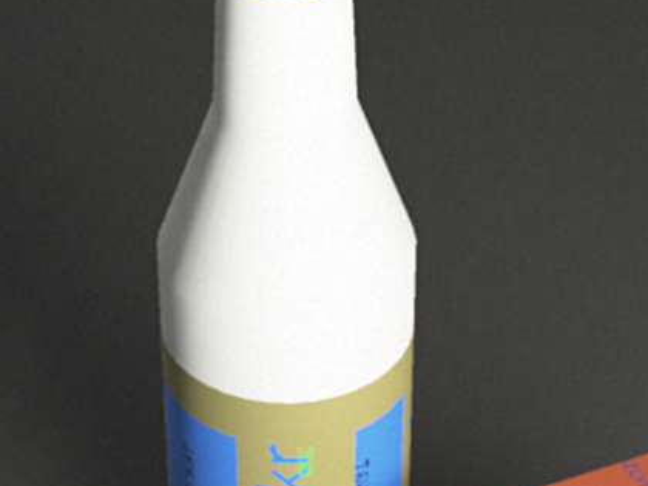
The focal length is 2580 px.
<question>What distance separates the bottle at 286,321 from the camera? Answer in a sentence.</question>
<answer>The camera is 57.4 cm from the bottle at 286,321.</answer>
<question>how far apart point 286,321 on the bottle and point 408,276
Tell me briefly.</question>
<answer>~3.4 cm</answer>
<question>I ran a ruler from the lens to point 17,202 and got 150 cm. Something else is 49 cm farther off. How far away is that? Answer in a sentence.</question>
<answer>It works out to 199 cm.</answer>
